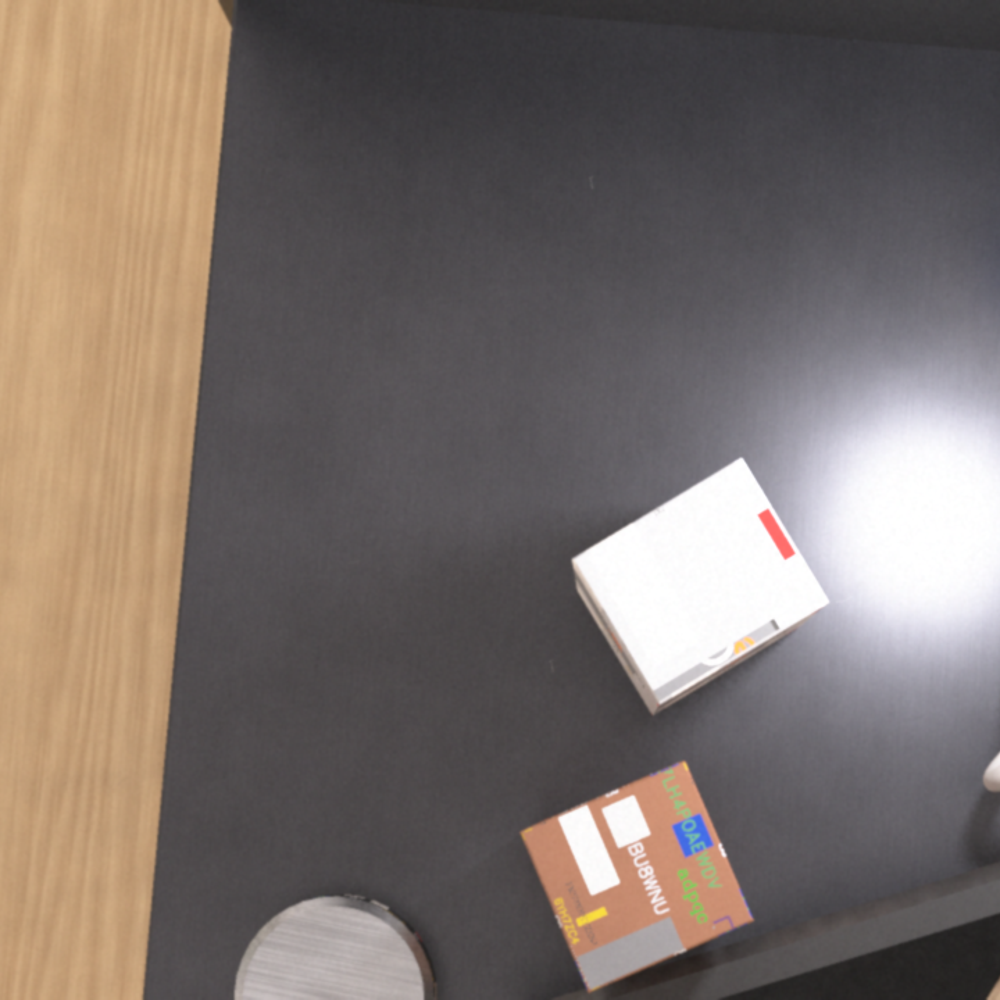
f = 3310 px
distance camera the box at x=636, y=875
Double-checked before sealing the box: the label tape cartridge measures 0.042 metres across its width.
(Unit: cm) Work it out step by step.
Real span ≈ 6.7 cm
Endpoints: (555, 911), (718, 840)
Span in the image = sqrt((718 - 555)^2 + (911 - 840)^2) = 178 px
Depth = focal length * real span / span in the image = 3310 * 6.7 / 178 = 124.6 cm
